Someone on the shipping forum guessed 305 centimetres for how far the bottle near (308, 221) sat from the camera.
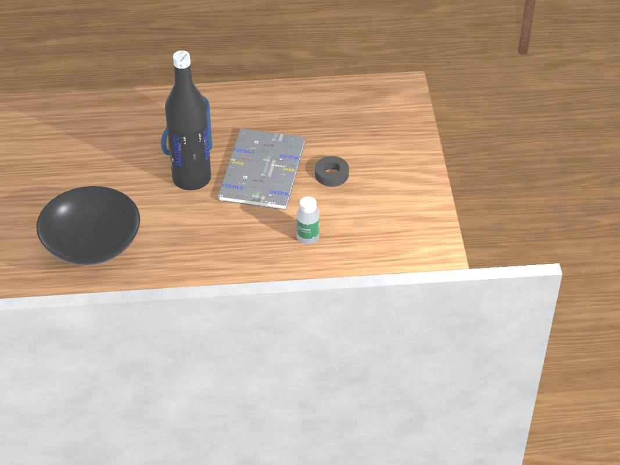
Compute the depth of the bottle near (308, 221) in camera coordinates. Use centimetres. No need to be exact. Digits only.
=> 244
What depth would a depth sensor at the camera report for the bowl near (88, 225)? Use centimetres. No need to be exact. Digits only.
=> 251
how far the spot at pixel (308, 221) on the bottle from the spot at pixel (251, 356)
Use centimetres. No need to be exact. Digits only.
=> 60
